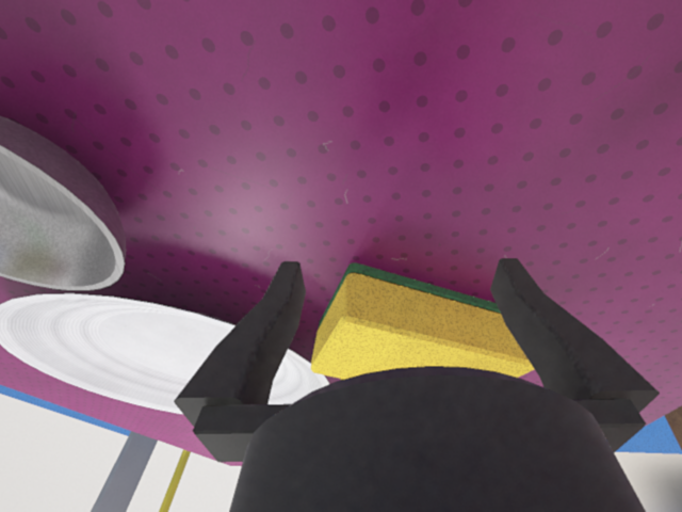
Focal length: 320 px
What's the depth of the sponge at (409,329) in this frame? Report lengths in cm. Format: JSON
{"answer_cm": 15}
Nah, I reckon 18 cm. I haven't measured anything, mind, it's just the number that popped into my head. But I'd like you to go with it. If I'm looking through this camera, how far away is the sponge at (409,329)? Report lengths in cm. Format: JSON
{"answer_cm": 15}
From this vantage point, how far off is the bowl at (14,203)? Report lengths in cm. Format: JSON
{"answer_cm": 16}
